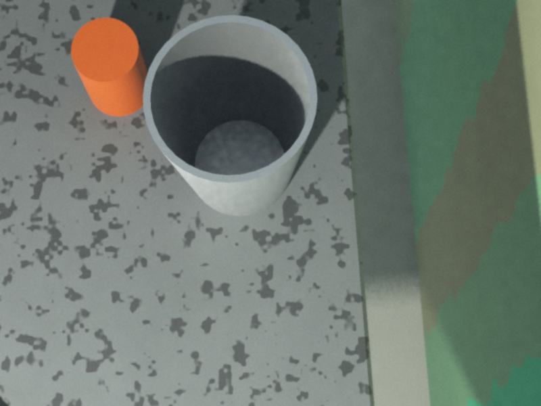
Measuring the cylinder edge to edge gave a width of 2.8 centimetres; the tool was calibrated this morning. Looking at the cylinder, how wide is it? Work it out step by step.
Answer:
True span = 2.8 cm (given)
There's nothing to calculate: the width is 2.8 cm.
